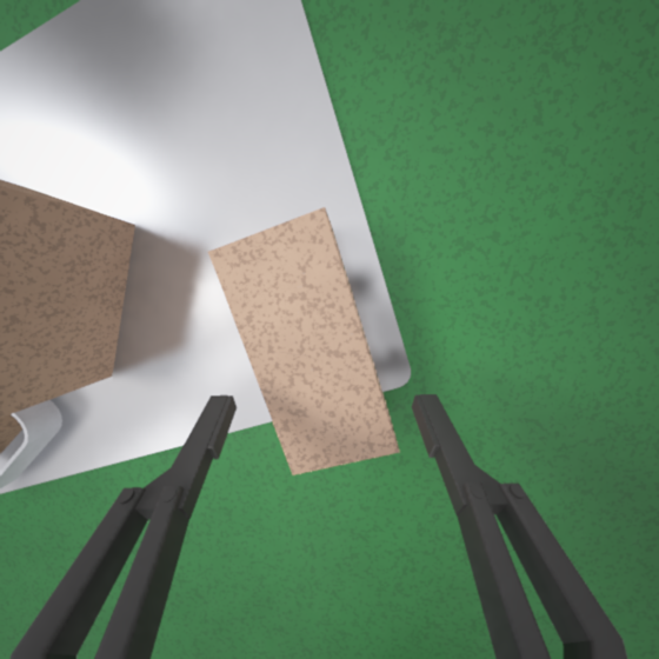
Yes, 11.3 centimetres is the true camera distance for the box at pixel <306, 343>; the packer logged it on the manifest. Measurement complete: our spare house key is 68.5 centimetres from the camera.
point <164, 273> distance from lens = 15.3 centimetres
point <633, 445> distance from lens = 14.4 centimetres
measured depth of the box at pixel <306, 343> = 11.3 centimetres
